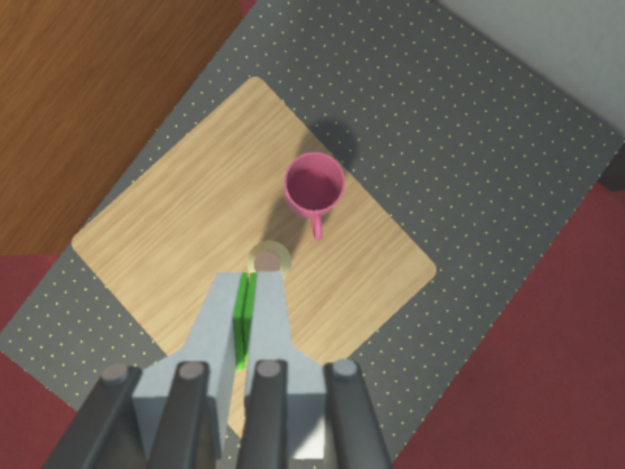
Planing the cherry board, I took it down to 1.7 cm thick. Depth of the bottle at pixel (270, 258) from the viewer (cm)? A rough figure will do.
37
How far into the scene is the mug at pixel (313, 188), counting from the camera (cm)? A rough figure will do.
53
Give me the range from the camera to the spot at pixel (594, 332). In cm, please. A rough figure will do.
140
